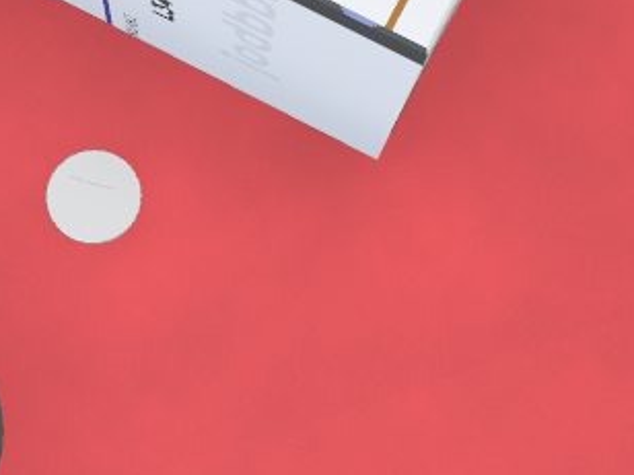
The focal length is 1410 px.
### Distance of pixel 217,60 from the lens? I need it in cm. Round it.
32 centimetres

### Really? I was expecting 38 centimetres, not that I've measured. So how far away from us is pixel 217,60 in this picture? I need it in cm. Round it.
32 centimetres

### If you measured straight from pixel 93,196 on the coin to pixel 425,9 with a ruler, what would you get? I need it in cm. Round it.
10 centimetres

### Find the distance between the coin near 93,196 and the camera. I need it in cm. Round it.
32 centimetres

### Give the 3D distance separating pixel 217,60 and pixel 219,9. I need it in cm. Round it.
3 centimetres

